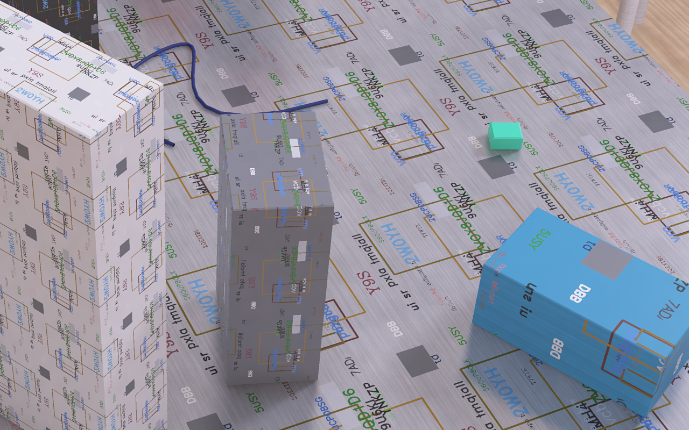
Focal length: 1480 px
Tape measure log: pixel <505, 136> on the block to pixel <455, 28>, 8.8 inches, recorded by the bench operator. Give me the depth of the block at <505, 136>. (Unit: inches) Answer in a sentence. Measured from the camera, the block at <505, 136> is 63.4 inches away.
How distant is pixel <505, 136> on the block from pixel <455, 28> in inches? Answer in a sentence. From pixel <505, 136> on the block to pixel <455, 28> it is 8.8 inches.
